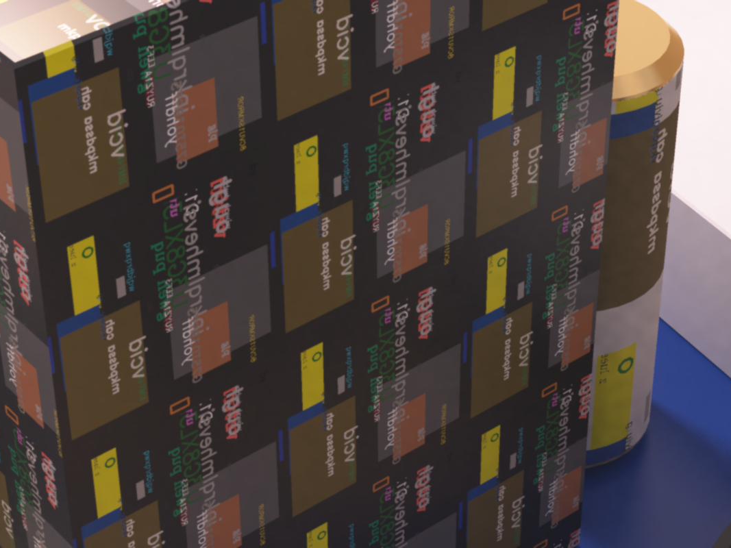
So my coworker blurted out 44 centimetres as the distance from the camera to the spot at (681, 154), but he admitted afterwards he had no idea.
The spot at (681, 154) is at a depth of 67 centimetres.
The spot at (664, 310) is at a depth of 68 centimetres.
